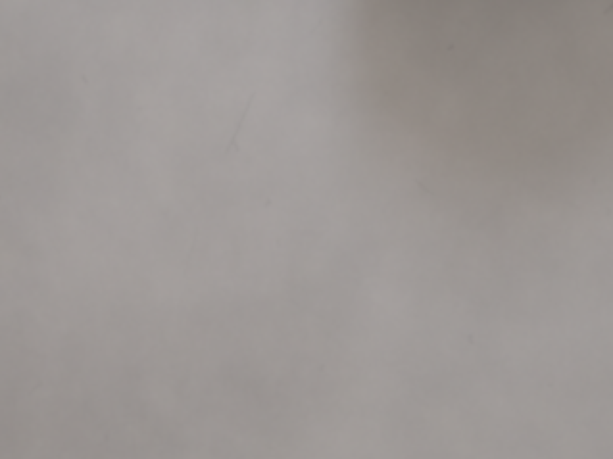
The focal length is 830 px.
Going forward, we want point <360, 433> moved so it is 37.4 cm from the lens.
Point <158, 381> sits 34.8 cm from the camera.
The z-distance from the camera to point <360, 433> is 30.9 cm.
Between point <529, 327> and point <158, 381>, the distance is 15.6 cm.
